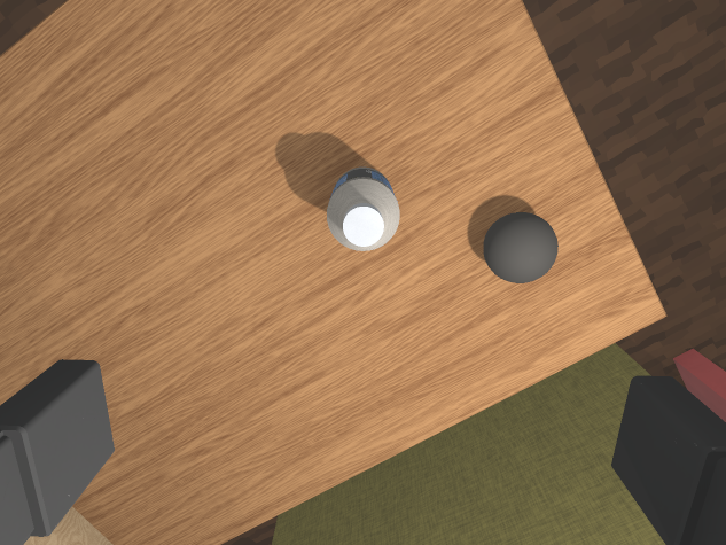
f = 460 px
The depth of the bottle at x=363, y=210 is 13.1 inches.
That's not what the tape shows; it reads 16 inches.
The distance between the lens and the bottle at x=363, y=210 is 16 inches.
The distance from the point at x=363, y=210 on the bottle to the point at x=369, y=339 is 9.9 inches.
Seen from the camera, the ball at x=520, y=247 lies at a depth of 19.4 inches.
